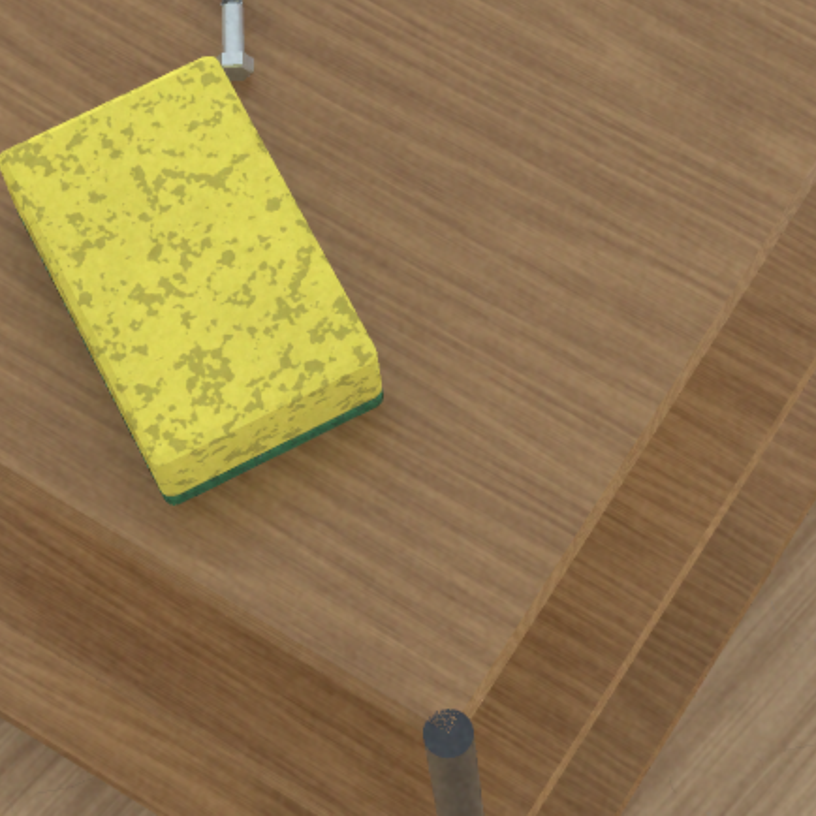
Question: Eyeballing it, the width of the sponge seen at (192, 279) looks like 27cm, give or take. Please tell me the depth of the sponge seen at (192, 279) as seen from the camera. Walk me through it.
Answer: True size ~ 6.2 cm
Edge pixels: (81, 334), (304, 220)
Apparent size = sqrt((304 - 81)**2 + (334 - 220)**2) = 250 px
Focal length ~ 3280 px
Depth = focal length * true size / apparent size = 3280 * 6.2 / 250 = 81.3 cm
